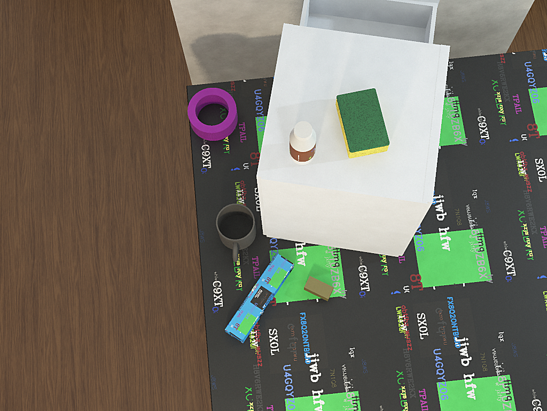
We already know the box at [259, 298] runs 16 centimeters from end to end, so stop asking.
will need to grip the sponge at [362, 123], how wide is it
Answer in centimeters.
6 centimeters
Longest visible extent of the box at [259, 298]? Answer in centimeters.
16 centimeters
